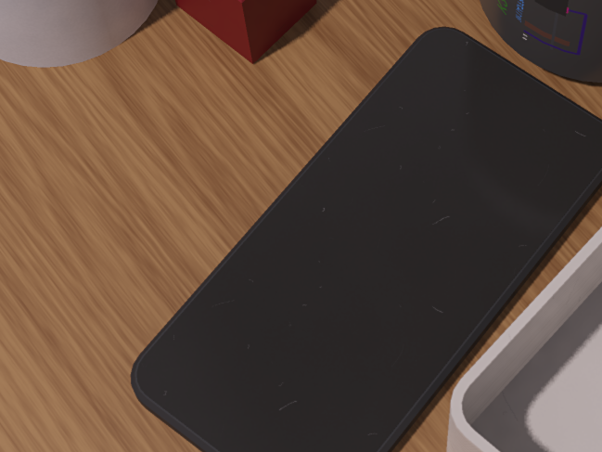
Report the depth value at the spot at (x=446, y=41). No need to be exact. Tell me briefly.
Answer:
Approximately 0.45 metres.
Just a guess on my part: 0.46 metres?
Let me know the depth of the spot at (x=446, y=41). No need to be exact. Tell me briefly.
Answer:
0.45 metres, roughly.
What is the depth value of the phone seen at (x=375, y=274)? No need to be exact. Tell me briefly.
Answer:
Depth: 0.42 metres.
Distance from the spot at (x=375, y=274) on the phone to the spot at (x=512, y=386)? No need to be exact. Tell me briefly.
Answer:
0.05 metres
